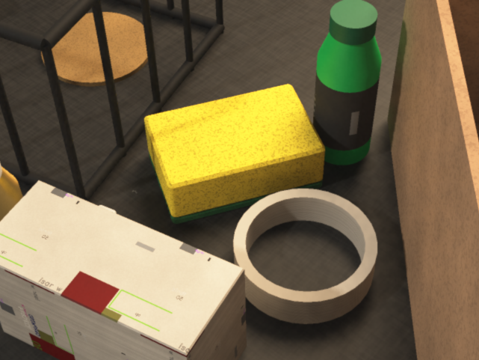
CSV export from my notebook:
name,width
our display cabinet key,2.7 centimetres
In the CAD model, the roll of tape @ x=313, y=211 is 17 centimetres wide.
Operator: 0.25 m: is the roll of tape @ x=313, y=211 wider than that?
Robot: No.
